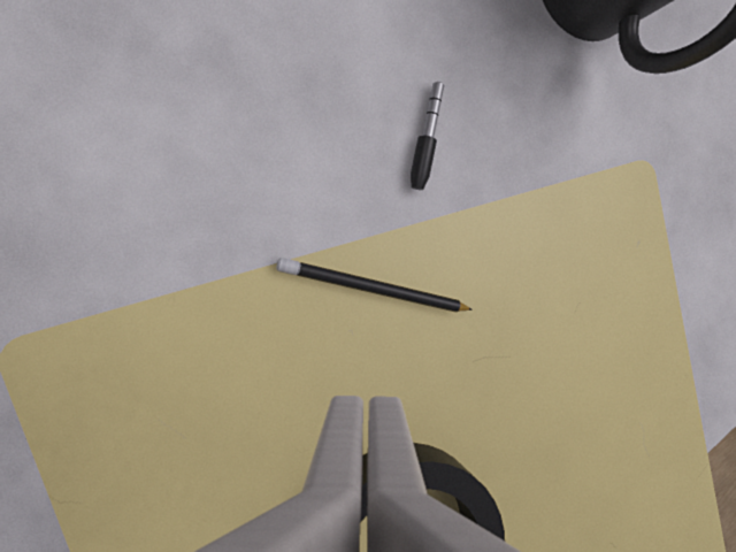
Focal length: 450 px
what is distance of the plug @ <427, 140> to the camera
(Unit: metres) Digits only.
0.231

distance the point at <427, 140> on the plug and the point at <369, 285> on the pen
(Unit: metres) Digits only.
0.08

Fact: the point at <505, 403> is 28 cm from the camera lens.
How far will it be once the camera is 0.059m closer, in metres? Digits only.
0.221

